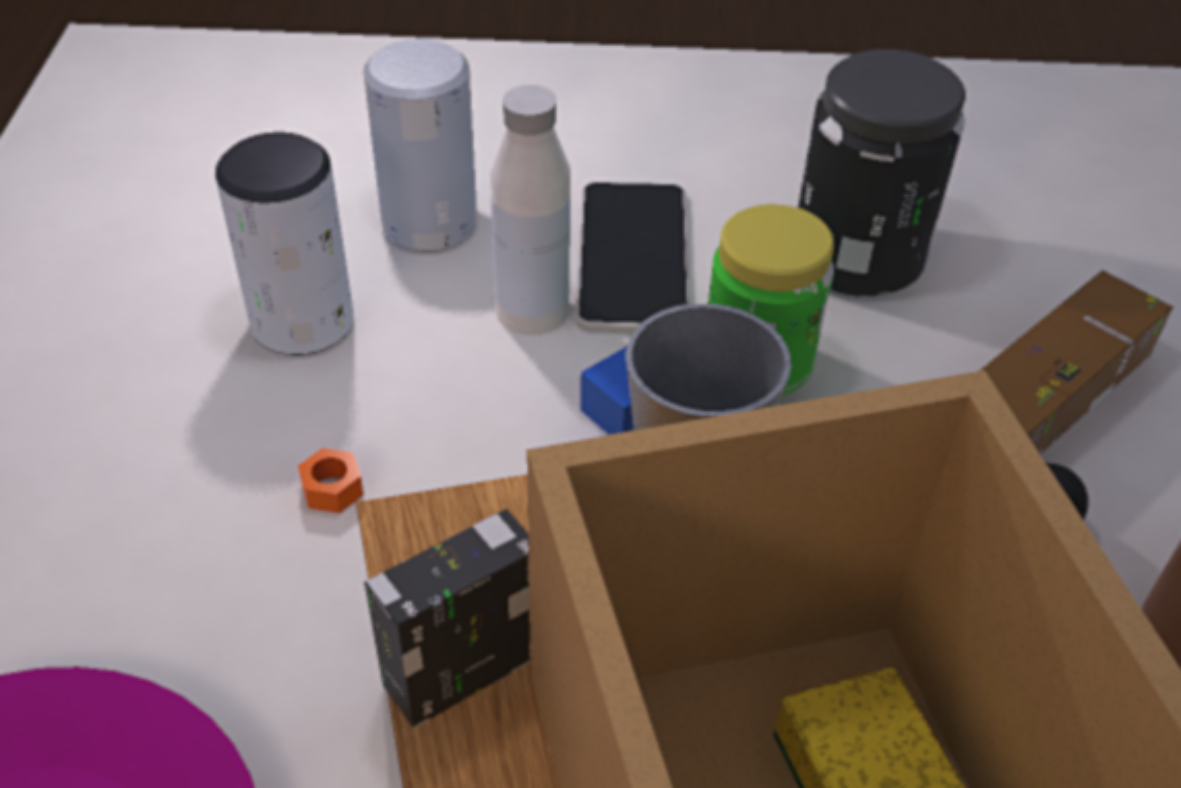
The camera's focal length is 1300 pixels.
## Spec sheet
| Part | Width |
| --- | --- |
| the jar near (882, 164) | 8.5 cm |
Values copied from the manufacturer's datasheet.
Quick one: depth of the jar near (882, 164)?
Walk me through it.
True size ≈ 8.5 cm (given)
Edges: (807, 159), (947, 187)
Size in pixels = sqrt((947 - 807)^2 + (187 - 159)^2) = 143 px
Distance from the camera = focal length * true size / size in pixels = 1300 * 8.5 / 143 = 77.3 cm
